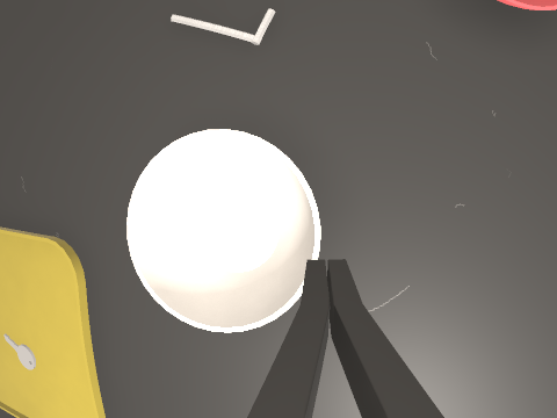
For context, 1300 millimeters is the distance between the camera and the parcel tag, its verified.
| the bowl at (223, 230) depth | 215 millimeters |
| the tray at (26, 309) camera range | 245 millimeters |
